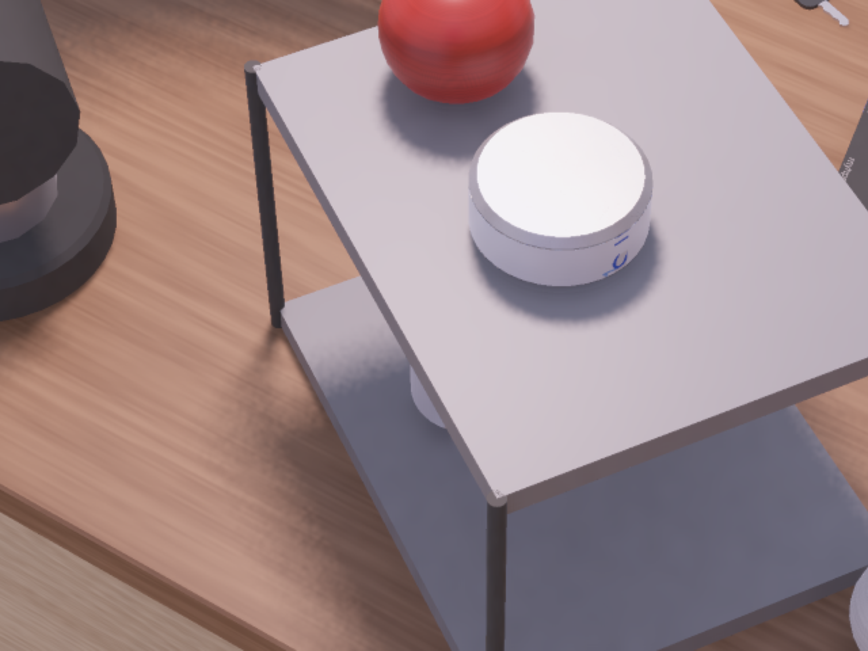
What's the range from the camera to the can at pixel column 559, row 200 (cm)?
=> 109.6 centimetres.
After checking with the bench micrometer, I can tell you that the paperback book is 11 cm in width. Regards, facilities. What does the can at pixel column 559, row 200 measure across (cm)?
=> 8.3 centimetres.
